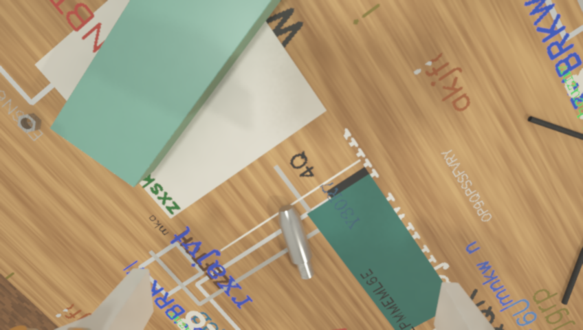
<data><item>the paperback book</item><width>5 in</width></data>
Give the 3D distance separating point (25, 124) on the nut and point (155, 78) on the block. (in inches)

About 3.8 in.

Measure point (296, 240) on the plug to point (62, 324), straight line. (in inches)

About 7.1 in.

